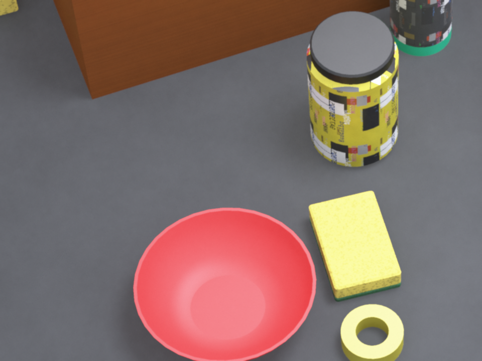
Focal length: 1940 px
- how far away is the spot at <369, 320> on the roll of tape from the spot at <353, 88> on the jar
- About 0.22 meters
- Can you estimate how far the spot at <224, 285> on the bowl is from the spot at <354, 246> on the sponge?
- About 0.13 meters
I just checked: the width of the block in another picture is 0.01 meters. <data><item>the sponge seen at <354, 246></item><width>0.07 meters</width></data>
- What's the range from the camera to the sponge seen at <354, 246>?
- About 1.92 meters
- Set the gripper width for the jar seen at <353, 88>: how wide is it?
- About 0.09 meters
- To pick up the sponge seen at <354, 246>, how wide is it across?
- 0.07 meters
